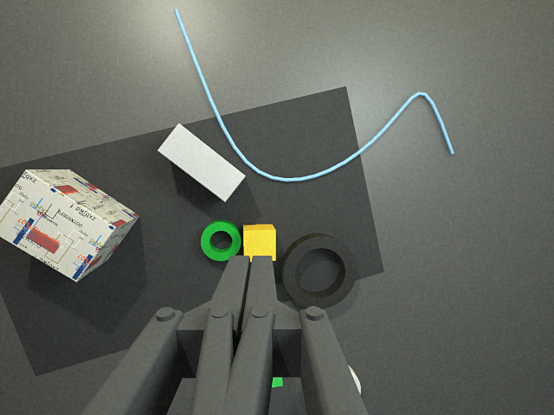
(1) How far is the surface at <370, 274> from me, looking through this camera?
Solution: 19.4 inches
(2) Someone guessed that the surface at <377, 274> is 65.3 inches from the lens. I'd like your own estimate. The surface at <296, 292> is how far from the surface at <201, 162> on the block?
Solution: 9.1 inches
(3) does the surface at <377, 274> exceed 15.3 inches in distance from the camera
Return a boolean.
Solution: true
